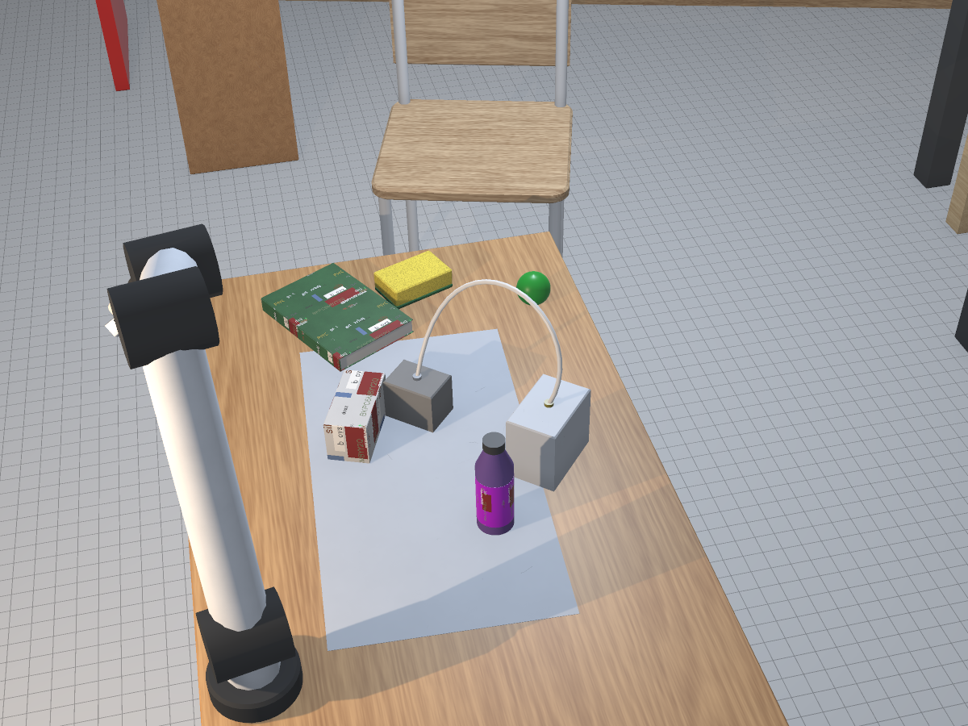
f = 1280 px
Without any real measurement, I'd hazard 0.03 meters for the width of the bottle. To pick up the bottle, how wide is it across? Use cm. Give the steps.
Distance from the camera ≈ 167.3 cm
Edge pixels: (475, 484), (513, 483)
Size in the image = √((513 − 475)² + (484 − 483)²) = 38 px
Physical size = distance from the camera × size in the image ÷ focal length = 167.3 × 38 ÷ 1280 = 5.0 cm
